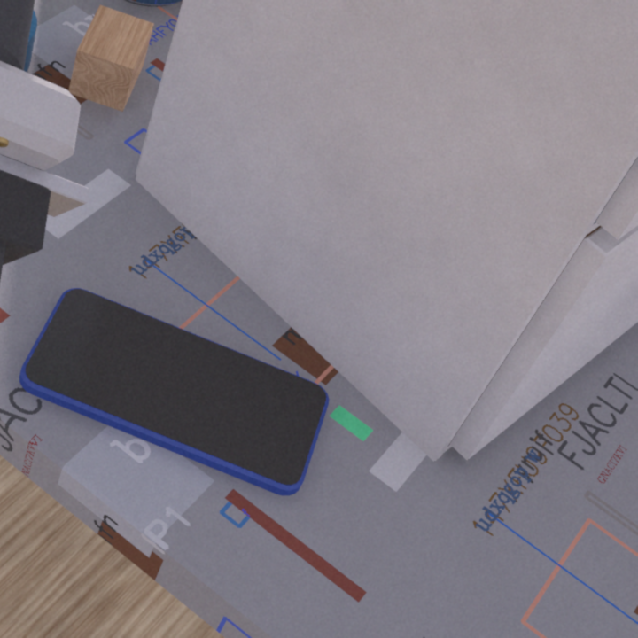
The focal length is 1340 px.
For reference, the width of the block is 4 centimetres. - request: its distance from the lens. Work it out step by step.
True size ≈ 4.0 cm (given)
Edge pixels: (79, 47), (141, 68)
Size in the image = sqrt((141 - 79)^2 + (68 - 47)^2) = 65 px
Depth = focal length * true size / size in the image = 1340 * 4.0 / 65 = 82.5 cm
